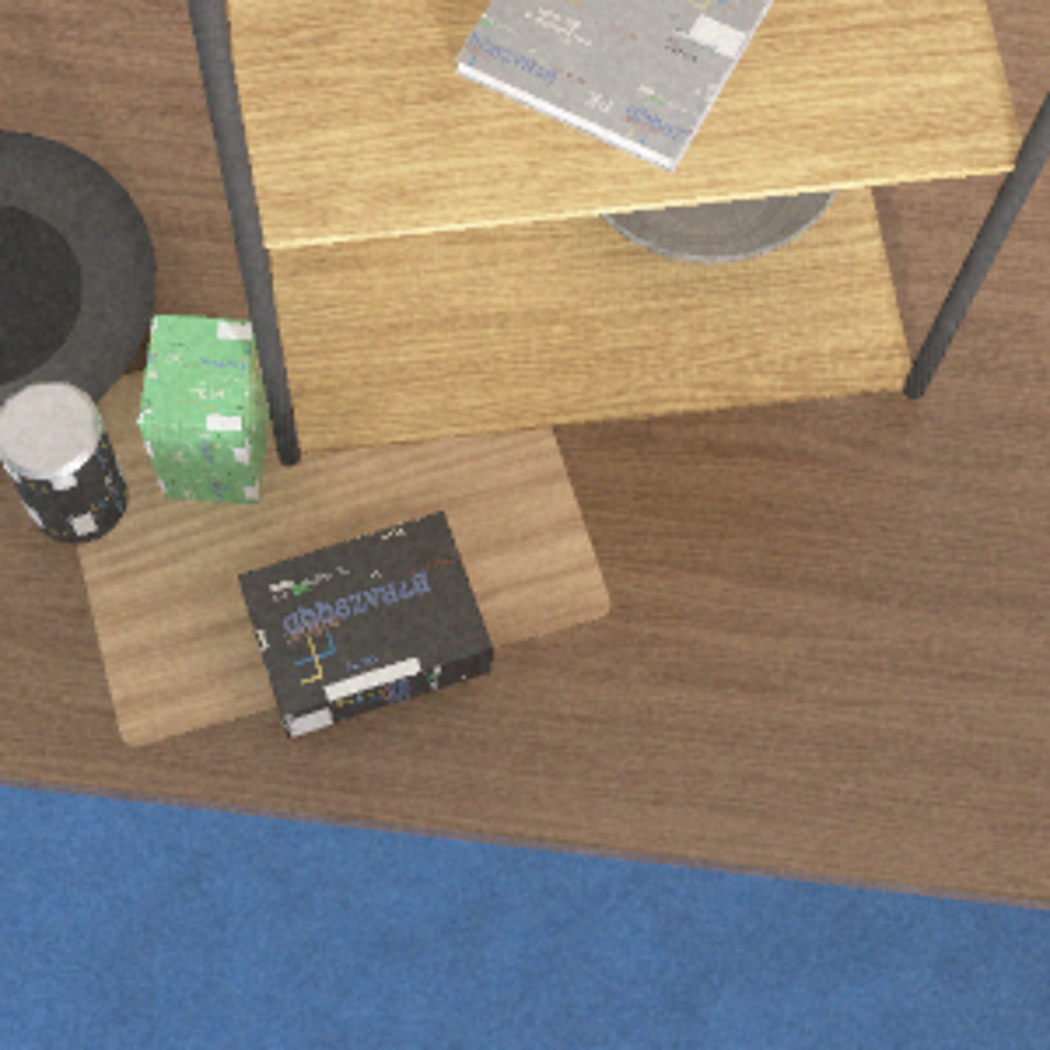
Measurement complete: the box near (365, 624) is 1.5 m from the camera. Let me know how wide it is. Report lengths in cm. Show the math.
Distance from the camera = 150.0 cm (given)
Edges: (264, 655), (471, 589)
Span in the image = √((471 - 264)² + (655 - 589)²) = 217 px
Focal length ≈ 2020 px
True span = distance from the camera · span in the image / focal length = 150.0 · 217 / 2020 = 16.1 cm
